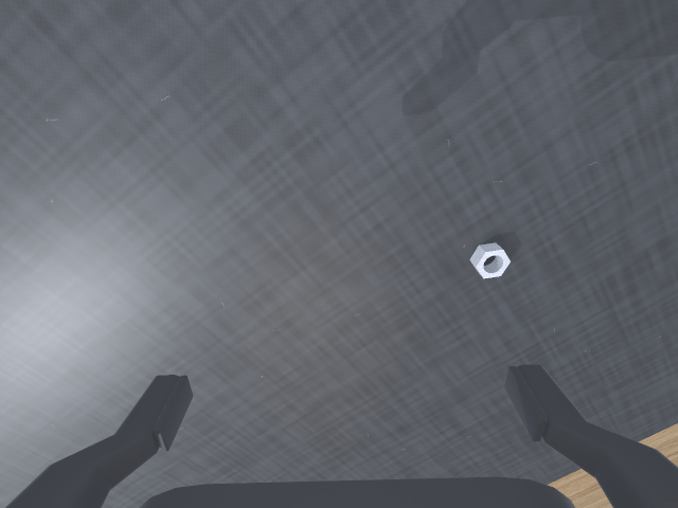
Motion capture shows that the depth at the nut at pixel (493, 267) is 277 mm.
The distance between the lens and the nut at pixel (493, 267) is 277 mm.
